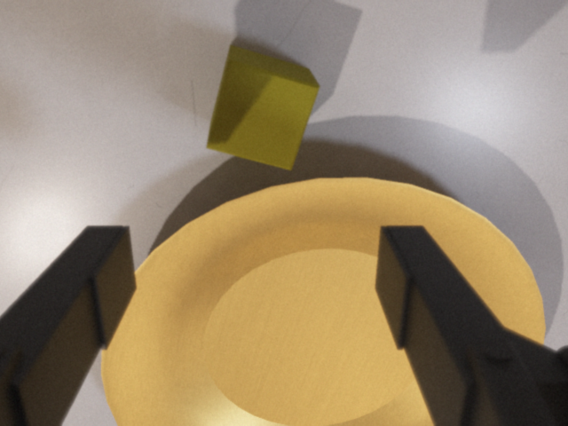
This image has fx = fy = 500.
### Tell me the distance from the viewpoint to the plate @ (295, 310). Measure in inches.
Maybe 8.7 in.

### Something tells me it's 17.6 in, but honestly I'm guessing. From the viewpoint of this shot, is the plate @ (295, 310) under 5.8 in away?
no

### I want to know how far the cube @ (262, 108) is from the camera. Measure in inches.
Its depth is about 6 in.

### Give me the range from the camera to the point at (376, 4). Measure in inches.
I'd estimate 6.6 in.

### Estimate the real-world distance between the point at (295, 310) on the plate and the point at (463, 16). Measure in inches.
That's roughly 5.2 in.

